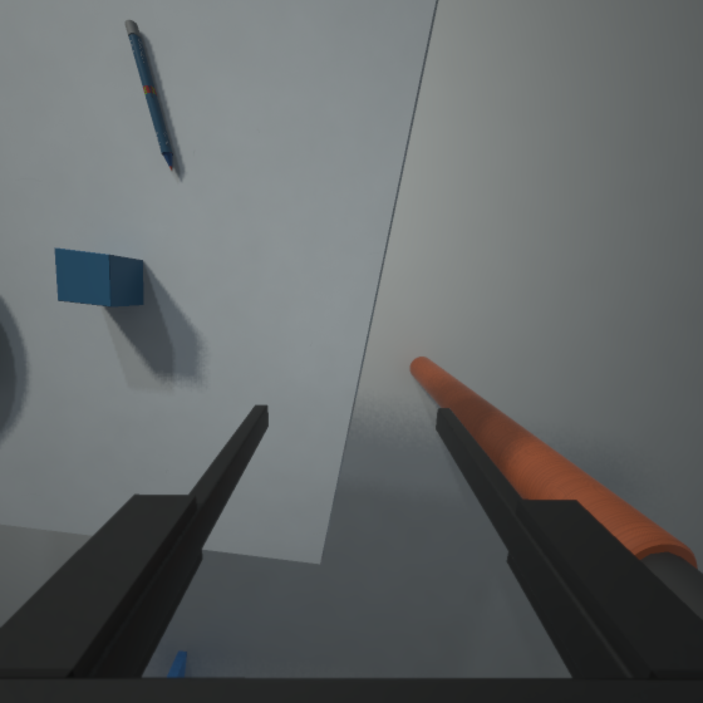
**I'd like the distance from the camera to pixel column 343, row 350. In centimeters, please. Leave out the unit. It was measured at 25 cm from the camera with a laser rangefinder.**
25

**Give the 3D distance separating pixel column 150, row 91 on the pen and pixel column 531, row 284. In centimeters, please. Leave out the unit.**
116.7

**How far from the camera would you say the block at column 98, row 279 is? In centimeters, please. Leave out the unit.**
19.8

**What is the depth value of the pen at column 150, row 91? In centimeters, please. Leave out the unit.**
20.2

